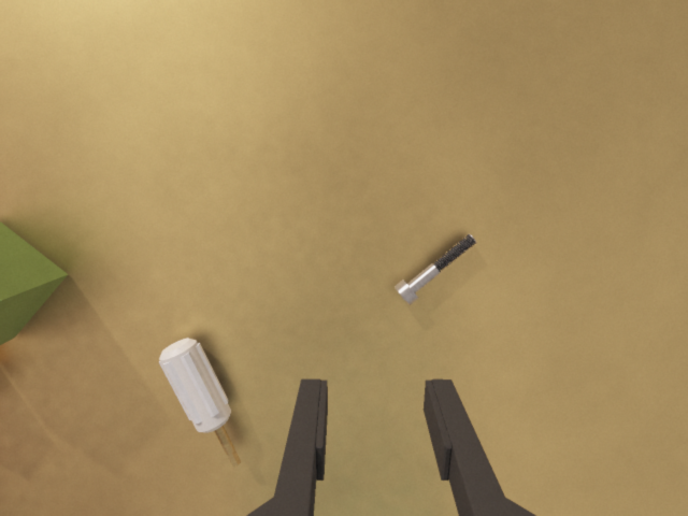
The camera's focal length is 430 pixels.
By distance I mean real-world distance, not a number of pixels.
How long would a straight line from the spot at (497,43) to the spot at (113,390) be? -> Around 31.9cm.
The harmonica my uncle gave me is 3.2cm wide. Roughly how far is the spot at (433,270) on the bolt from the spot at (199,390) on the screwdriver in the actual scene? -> Just about 15.8cm.
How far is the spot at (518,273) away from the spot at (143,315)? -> About 24cm, straight-line.
